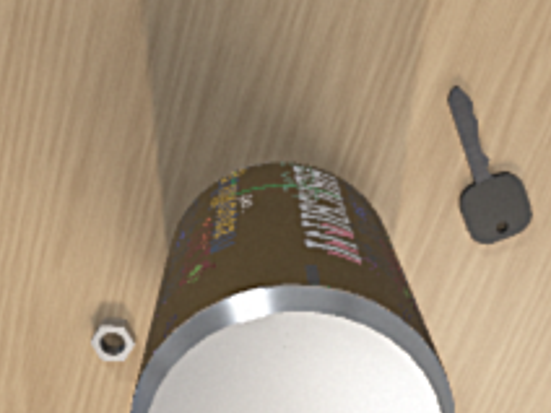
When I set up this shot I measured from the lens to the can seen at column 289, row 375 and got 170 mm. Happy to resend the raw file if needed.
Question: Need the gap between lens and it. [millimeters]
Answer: 170 mm

